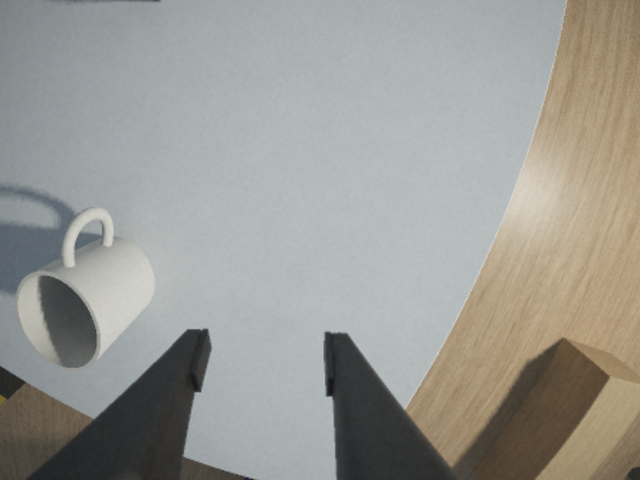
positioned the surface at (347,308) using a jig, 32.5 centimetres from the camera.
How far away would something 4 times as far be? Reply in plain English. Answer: That comes to 130 centimetres.
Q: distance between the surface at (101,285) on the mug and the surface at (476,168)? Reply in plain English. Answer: It comes to 31.2 centimetres.
